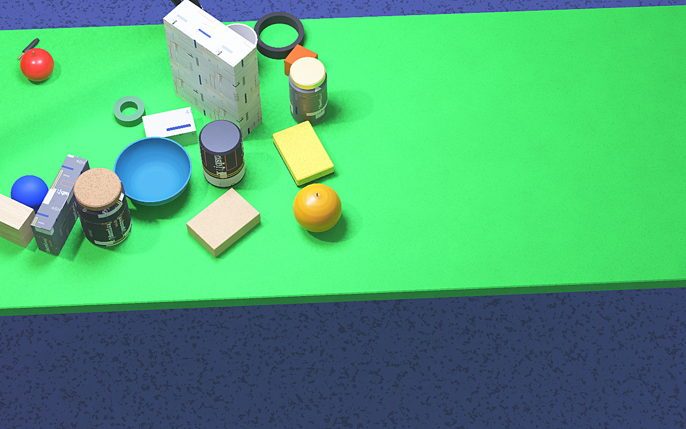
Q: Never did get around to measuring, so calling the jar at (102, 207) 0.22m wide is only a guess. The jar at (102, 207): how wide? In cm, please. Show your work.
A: Depth ≈ 238.5 cm
Opposite edges: (77, 213), (126, 200)
Size in pixels = √((126 - 77)² + (213 - 200)²) = 51 px
Focal length ≈ 1440 px
Physical size = depth × size in pixels / focal length = 238.5 × 51 / 1440 = 8.4 cm
